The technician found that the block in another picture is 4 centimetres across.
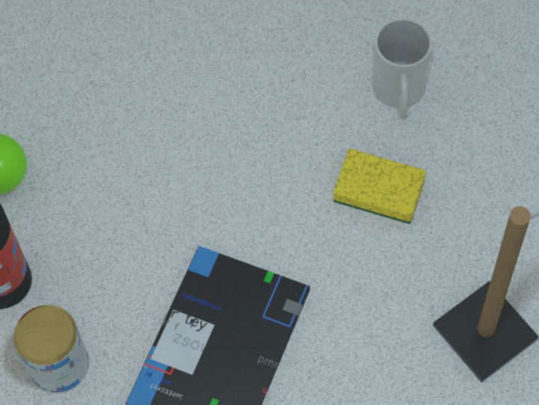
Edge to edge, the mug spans 7 centimetres.
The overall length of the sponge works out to 11 centimetres.
